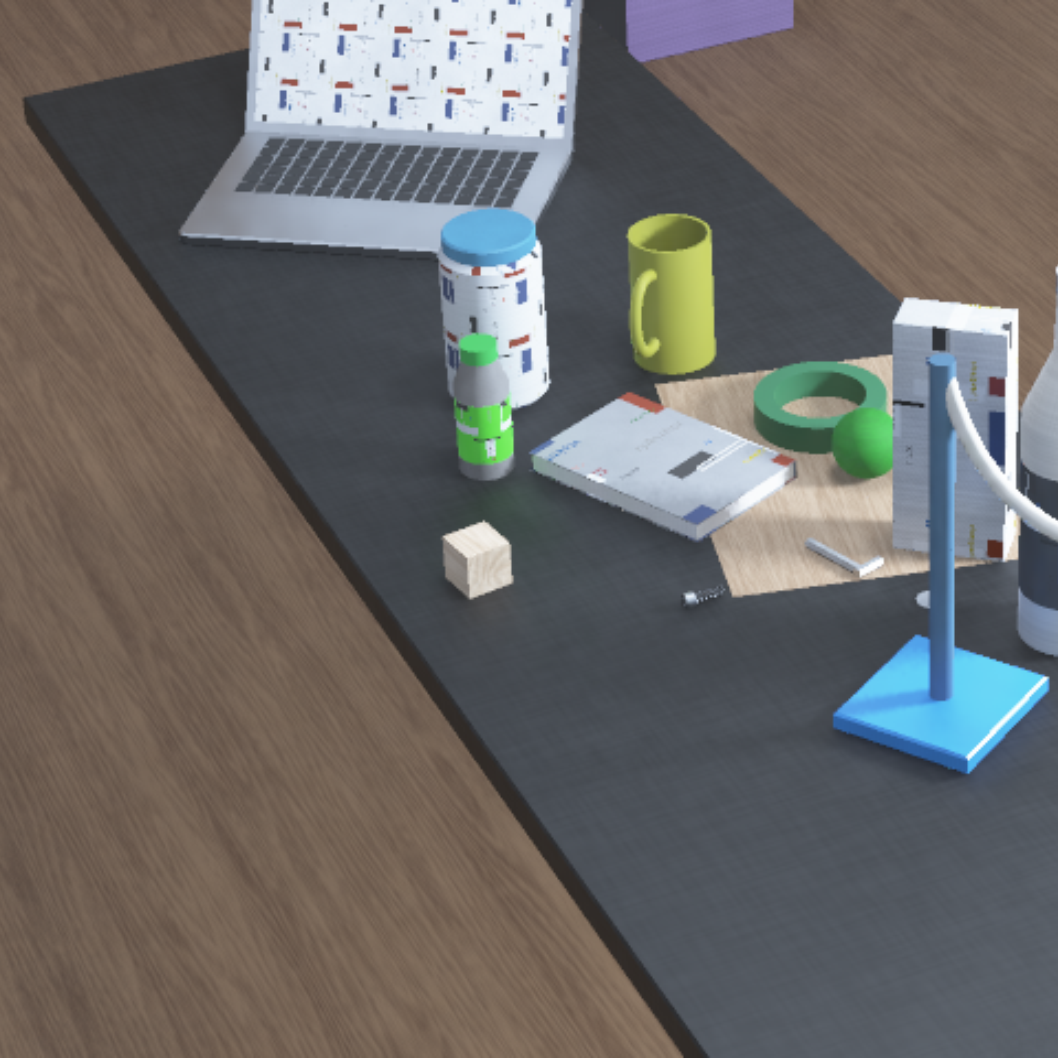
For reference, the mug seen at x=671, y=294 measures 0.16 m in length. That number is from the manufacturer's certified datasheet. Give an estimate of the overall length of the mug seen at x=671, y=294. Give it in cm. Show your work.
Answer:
Actual size ≈ 16.0 cm (given)
There's nothing to calculate: the length is 16.0 cm.
